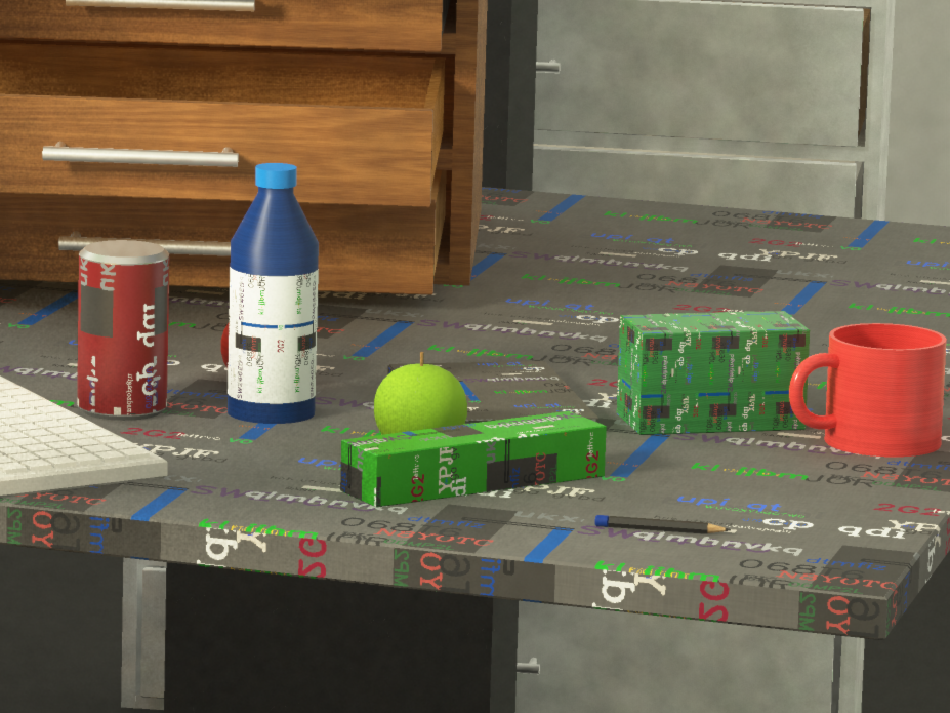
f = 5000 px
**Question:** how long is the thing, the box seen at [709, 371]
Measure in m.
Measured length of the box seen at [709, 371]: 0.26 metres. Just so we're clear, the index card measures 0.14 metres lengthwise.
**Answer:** 0.26 metres

